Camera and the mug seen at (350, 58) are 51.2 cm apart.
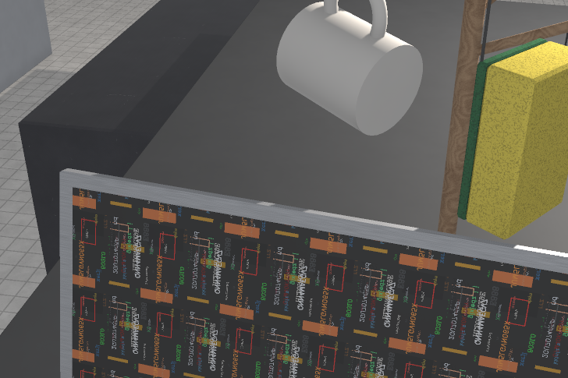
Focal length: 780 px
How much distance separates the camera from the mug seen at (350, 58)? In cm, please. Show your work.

Depth ~ 51.2 cm (given)
There's nothing to calculate: the depth is 51.2 cm.
